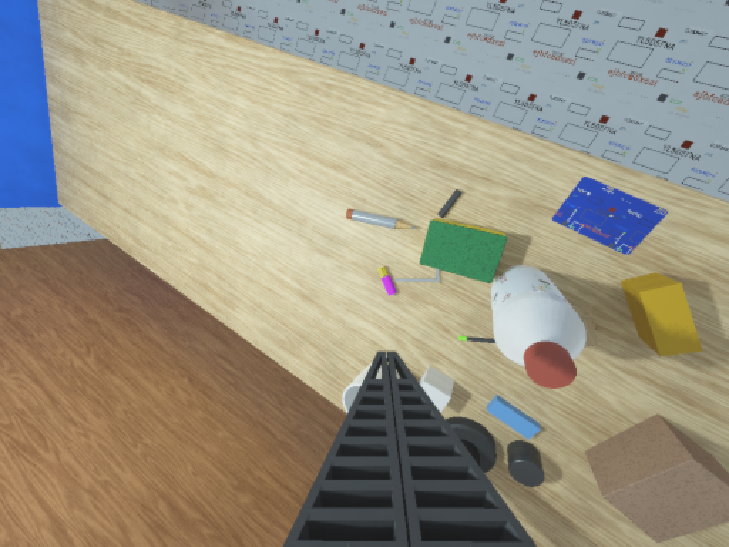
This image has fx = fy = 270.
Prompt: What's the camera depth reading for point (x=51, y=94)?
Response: Depth: 66.4 cm.

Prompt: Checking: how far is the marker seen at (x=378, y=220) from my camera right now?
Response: Somewhere near 38.6 cm.

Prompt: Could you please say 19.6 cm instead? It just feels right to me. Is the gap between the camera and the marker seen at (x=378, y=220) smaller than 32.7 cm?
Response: no

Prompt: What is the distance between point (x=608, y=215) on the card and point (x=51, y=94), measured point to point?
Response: Around 117 cm, point to point.

